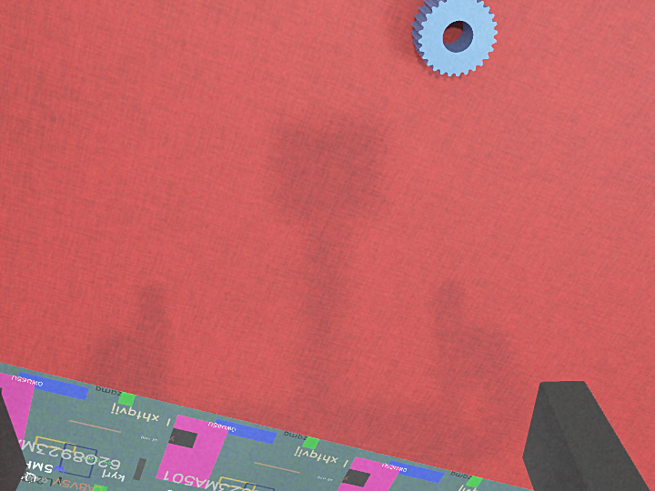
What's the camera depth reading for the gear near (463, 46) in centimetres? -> 26.3 centimetres.
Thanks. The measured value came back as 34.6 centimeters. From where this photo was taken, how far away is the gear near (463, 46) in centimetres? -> 34.6 centimetres.
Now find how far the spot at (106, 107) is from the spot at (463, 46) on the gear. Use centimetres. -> 20.4 centimetres.
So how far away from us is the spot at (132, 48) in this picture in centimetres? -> 35.6 centimetres.
